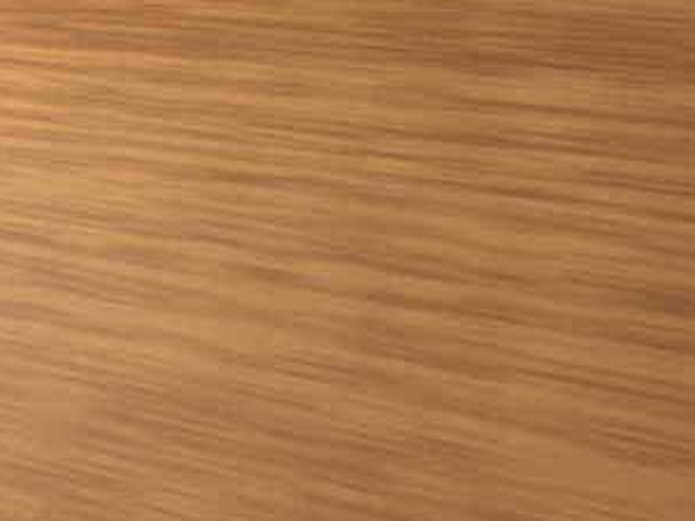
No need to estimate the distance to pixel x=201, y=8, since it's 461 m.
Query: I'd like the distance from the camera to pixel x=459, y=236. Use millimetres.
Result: Approx. 351mm
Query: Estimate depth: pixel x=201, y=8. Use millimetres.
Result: It looks closer to 461mm, so I'd double-check that 461 m.
